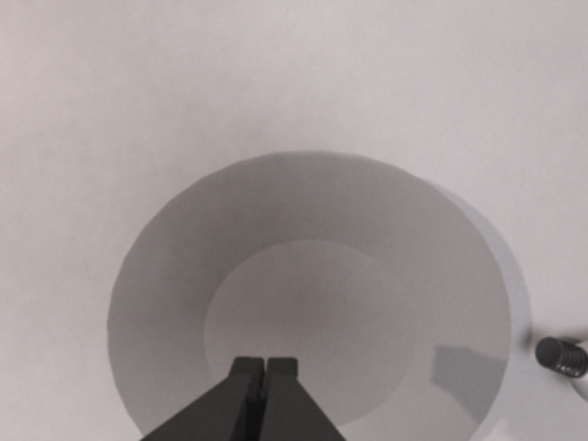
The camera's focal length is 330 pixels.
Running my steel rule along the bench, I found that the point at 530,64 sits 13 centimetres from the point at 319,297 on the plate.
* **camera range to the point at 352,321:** 15.2 centimetres.
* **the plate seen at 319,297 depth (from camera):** 15 centimetres.
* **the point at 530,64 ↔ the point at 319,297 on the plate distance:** 13 centimetres.
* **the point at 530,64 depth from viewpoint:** 13.4 centimetres.
